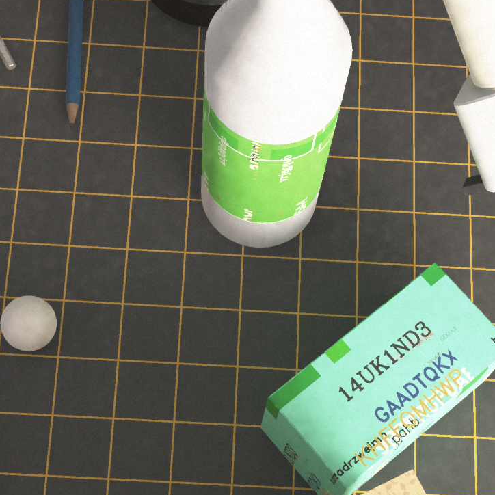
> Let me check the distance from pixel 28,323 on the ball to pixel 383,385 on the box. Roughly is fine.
~21 cm
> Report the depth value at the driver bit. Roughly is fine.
~83 cm
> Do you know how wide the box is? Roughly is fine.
~7 cm
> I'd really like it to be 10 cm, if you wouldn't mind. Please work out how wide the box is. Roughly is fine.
~7 cm
